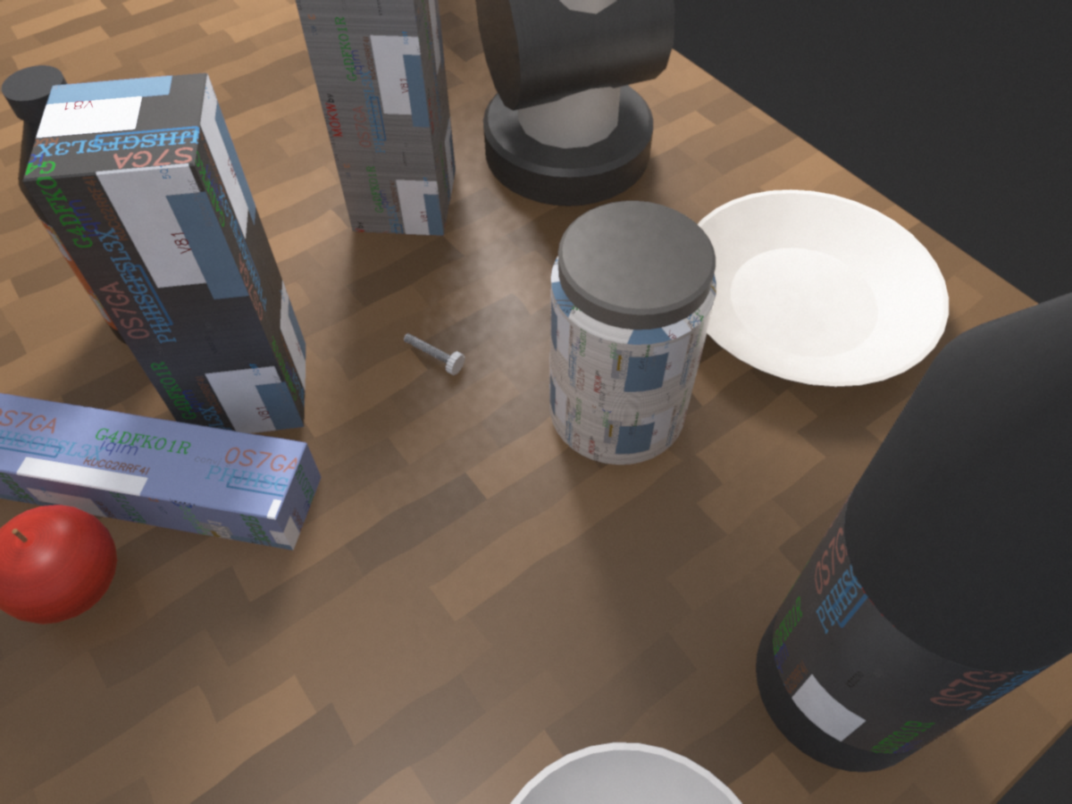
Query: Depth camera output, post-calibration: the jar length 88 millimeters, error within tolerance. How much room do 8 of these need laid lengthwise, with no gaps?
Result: That comes to 704 millimeters.
